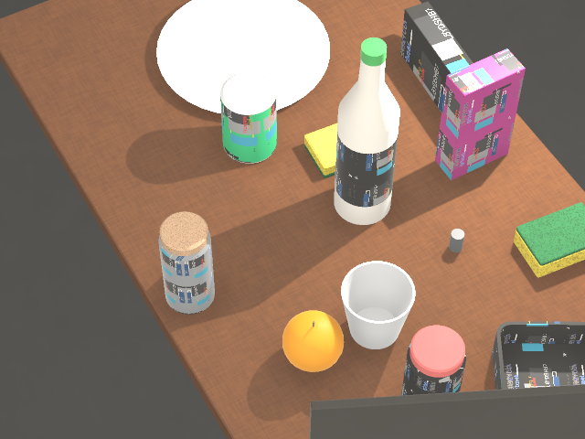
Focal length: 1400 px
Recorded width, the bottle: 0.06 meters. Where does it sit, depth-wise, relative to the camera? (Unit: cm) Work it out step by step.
True span ≈ 6.0 cm (your figure)
Edge pixels: (338, 129), (398, 133)
Apparent span = √((398 − 338)² + (133 − 129)²) = 60 px
Distance from the camera = focal length × true span ÷ apparent span = 1400 × 6.0 ÷ 60 = 140.0 cm
